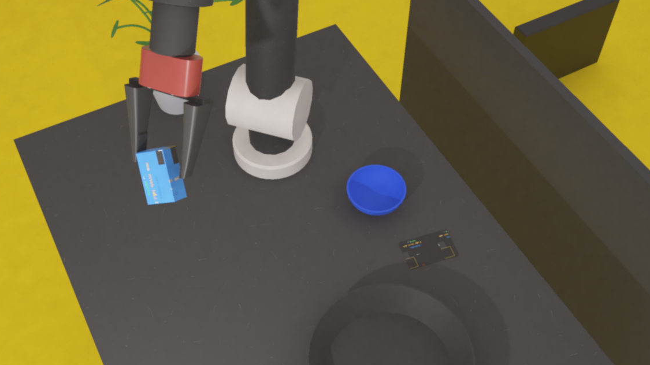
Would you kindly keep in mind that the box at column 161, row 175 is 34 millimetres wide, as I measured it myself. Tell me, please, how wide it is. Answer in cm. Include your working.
Actual size: about 3.4 cm (from the question)
No estimate is needed, so the answer is 3.4 cm.
